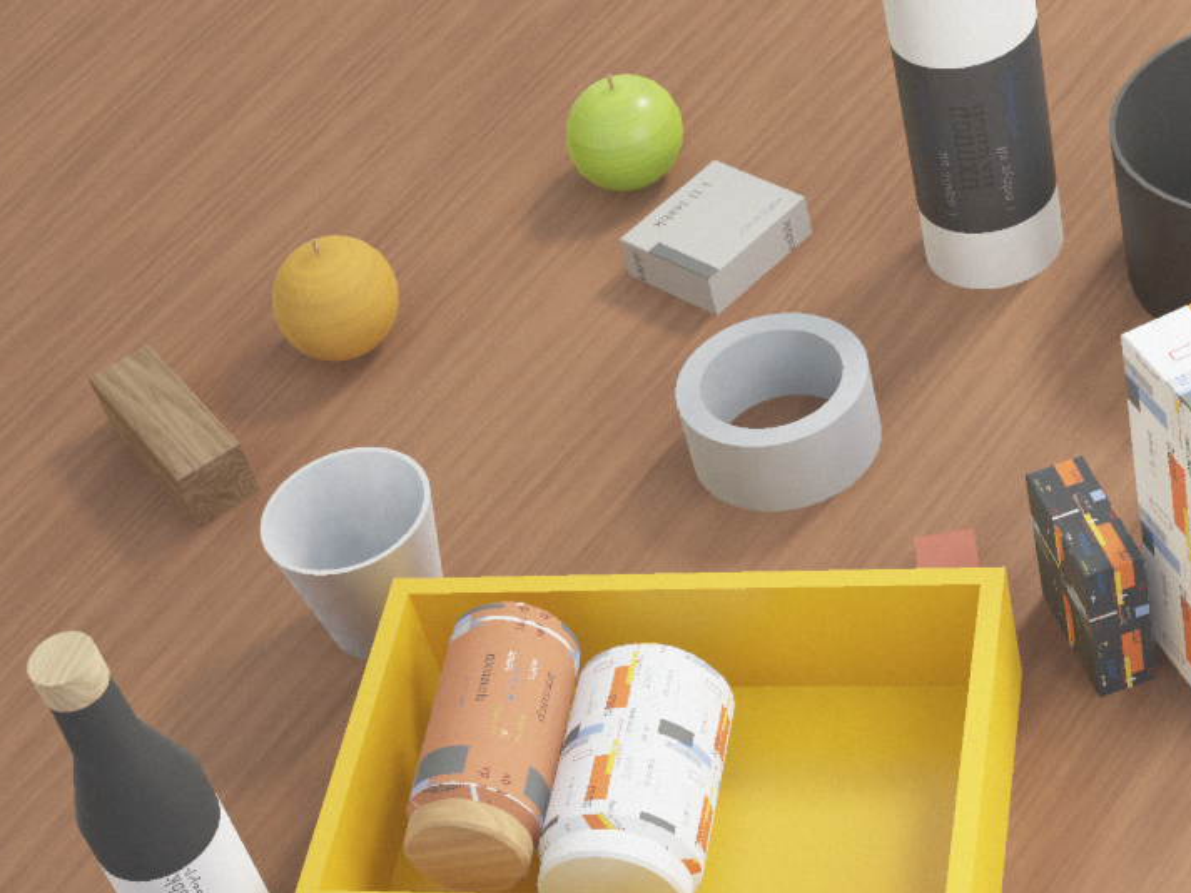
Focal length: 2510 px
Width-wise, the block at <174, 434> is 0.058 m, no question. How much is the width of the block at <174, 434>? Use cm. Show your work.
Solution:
Actual size ≈ 5.8 cm, as given
So the width is 5.8 cm.
